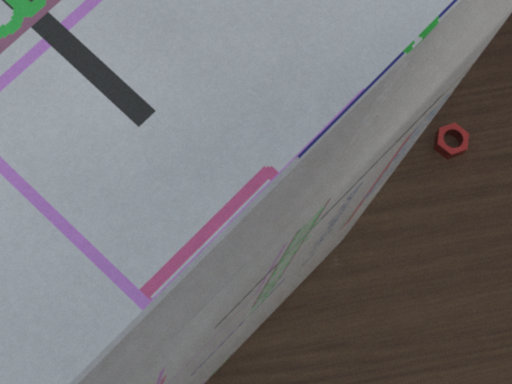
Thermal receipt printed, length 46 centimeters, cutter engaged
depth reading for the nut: 51.3 centimeters
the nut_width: 1.4 centimeters
